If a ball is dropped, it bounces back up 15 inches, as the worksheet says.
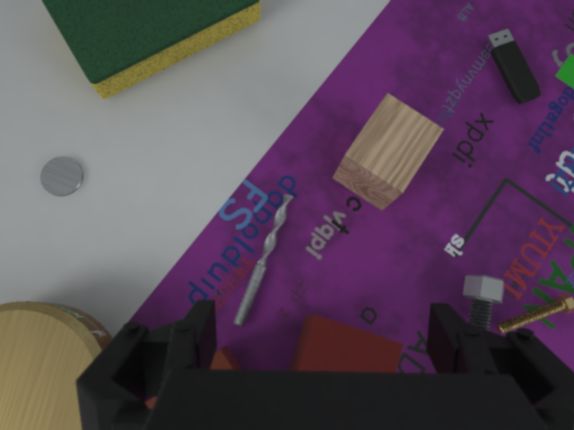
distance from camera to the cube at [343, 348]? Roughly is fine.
About 9 inches.
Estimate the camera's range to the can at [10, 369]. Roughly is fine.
About 9 inches.
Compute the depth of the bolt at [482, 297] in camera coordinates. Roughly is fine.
About 10 inches.
